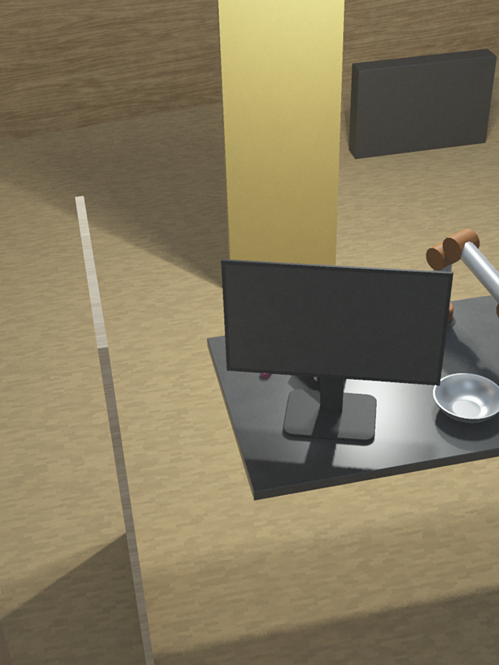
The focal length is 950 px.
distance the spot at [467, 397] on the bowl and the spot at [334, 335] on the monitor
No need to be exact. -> 0.4 m
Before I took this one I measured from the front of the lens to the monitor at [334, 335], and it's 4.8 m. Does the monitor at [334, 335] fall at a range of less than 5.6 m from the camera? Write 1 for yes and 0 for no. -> 1
